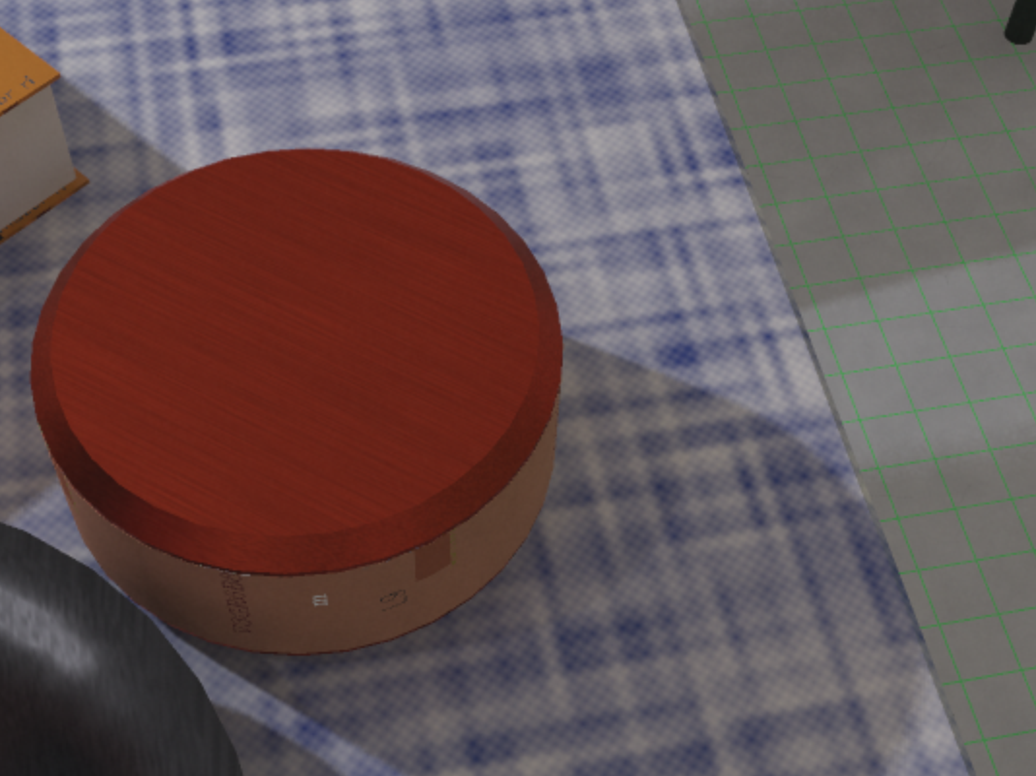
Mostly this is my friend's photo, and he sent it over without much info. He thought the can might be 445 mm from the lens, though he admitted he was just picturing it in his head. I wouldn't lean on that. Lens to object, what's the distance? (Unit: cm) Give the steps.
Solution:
True span ~ 8.2 cm
Endpoints: (31, 383), (557, 418)
Span in pixels = sqrt((557 - 31)**2 + (418 - 383)**2) = 527 px
Focal length ~ 1650 px
Depth = focal length * true span / span in pixels = 1650 * 8.2 / 527 = 25.7 cm
